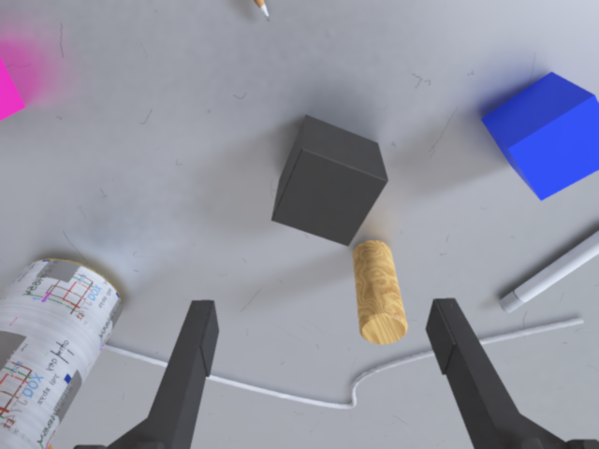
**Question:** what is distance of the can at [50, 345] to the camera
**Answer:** 19.7 centimeters

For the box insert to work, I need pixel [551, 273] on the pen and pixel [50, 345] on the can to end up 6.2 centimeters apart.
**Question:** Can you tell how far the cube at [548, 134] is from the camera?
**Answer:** 14.3 centimeters

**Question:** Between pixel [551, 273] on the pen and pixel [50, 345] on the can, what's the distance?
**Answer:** 27.7 centimeters

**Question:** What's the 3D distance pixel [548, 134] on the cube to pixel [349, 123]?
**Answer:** 8 centimeters

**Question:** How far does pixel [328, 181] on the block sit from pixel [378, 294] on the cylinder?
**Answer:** 6.4 centimeters

